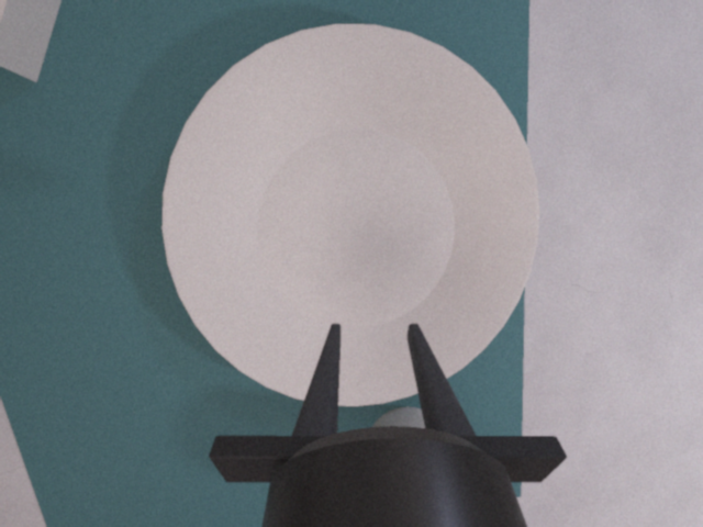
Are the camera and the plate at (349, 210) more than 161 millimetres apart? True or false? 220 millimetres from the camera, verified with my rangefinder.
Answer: true
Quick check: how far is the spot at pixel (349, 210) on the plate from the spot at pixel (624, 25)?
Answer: 252 millimetres
